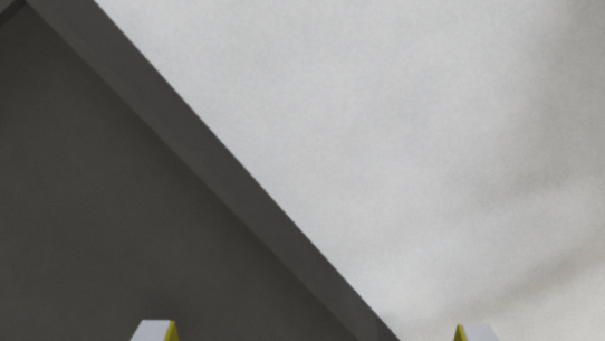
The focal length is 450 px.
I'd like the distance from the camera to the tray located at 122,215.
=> 10.5 centimetres.
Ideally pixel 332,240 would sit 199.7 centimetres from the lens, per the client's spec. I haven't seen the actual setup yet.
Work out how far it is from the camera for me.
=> 11.3 centimetres.
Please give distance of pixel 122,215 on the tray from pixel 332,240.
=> 5 centimetres.
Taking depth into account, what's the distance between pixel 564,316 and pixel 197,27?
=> 12.5 centimetres.
